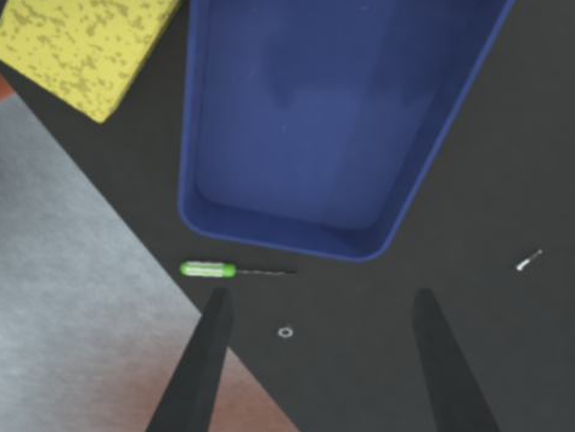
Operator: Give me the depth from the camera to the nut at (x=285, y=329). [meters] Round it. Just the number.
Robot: 0.36
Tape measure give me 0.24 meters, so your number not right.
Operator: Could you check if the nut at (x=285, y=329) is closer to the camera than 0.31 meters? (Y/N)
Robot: Y.
